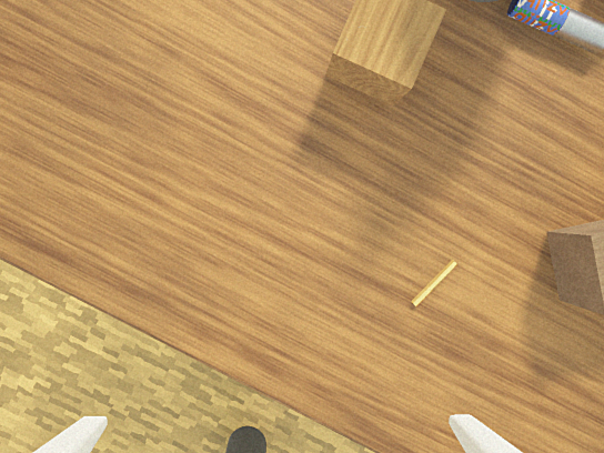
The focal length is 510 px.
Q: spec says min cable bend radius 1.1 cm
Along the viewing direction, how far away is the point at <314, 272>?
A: ~26.5 cm
